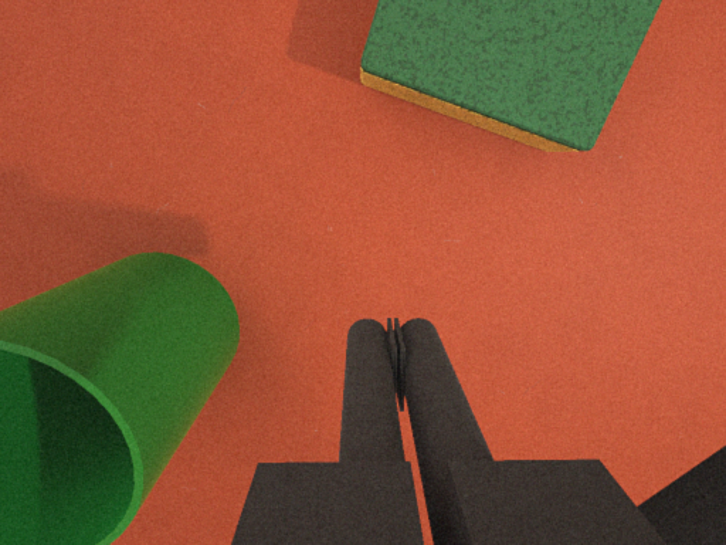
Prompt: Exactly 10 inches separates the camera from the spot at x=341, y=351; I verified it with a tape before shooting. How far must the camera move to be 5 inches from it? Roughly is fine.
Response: That comes to 5 inches.

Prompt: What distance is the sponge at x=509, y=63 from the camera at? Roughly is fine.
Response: It's 7 inches away.

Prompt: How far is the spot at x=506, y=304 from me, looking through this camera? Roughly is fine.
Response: That's 10 inches.

